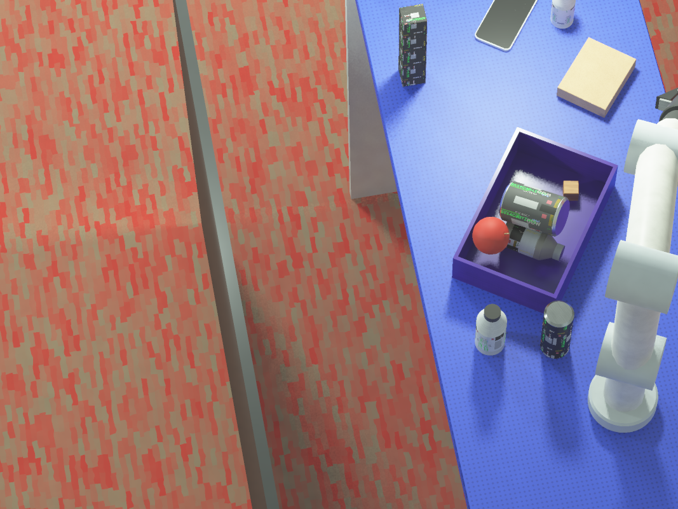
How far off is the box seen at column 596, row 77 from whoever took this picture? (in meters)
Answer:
4.84 m.
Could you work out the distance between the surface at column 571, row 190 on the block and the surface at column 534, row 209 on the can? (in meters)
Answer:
0.15 m.
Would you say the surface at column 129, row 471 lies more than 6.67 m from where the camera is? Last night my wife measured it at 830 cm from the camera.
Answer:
Yes.
